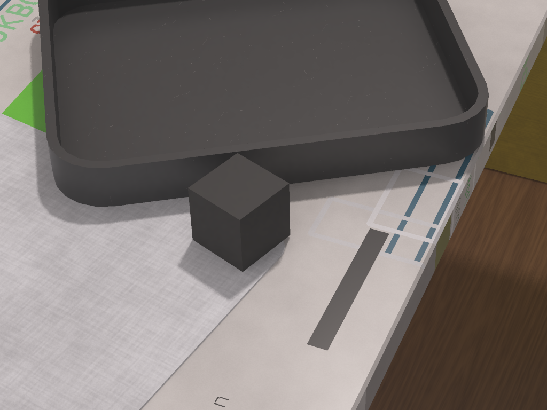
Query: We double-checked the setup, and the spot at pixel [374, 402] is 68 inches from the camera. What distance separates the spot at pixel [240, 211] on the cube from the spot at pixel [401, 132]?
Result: 5.2 inches
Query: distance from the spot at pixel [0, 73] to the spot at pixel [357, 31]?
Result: 10.3 inches
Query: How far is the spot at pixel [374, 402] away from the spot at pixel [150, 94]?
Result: 35.5 inches
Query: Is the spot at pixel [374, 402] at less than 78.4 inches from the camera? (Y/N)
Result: Y
